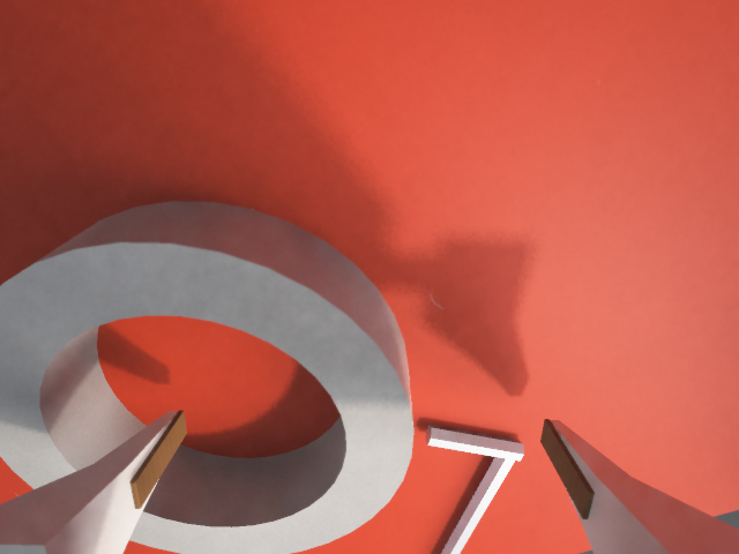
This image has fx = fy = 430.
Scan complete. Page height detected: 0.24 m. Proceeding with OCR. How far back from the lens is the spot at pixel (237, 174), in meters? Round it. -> 0.1
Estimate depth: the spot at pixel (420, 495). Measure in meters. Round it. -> 0.16
